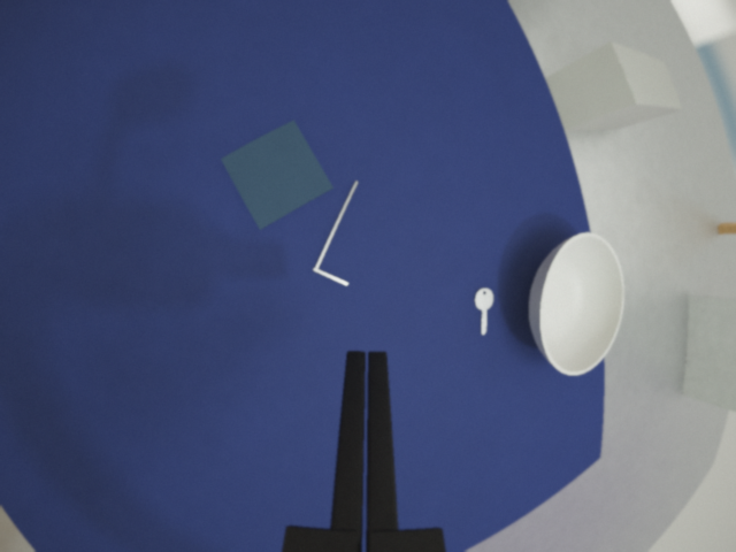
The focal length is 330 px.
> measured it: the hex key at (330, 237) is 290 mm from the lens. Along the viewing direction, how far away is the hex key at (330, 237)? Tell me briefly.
Using the given value, 290 mm.
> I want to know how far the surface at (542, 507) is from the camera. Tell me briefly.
1343 mm.
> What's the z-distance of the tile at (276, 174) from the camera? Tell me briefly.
276 mm from the camera.
